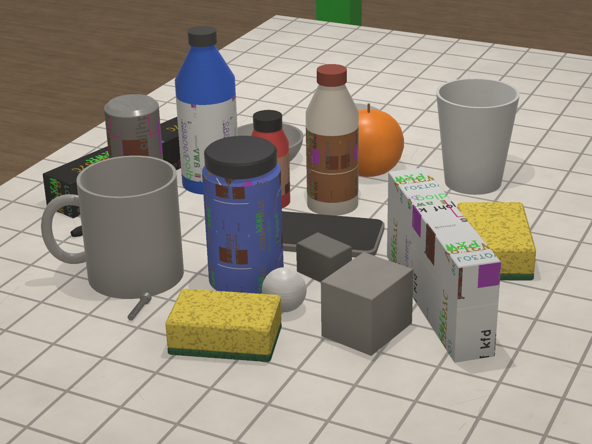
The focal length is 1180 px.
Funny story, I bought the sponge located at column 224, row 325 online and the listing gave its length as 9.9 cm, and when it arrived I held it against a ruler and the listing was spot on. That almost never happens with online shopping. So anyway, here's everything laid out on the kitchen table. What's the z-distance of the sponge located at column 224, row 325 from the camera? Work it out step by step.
Physical size ≈ 9.9 cm (given)
Endpoints: (166, 321), (280, 329)
Size in pixels = √((280 - 166)² + (329 - 321)²) = 114 px
Depth = focal length · physical size / size in pixels = 1180 · 9.9 / 114 = 102.5 cm
